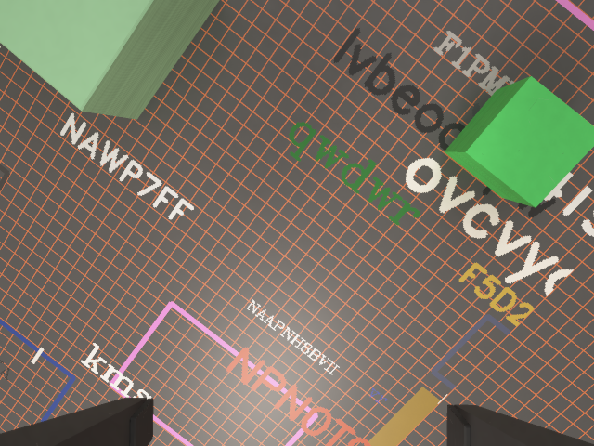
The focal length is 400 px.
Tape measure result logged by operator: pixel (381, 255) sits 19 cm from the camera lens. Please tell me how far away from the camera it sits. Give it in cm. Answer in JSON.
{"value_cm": 19}
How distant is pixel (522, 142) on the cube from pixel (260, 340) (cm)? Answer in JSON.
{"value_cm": 14.7}
